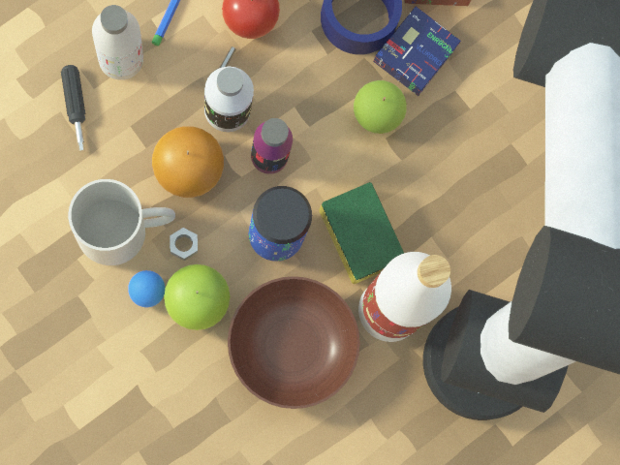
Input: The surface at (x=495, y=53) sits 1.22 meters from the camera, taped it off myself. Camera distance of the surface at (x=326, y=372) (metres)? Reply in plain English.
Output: The distance from the camera to the surface at (x=326, y=372) is 1.14 meters.
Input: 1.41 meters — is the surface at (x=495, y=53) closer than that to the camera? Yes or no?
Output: yes
